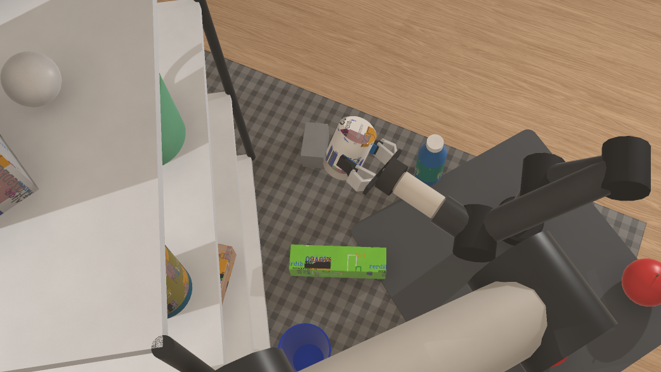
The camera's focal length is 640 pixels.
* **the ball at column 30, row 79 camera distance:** 48.6 centimetres
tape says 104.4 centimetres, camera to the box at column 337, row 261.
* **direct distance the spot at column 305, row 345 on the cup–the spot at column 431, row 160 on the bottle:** 36.1 centimetres
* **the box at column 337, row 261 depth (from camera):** 104.4 centimetres
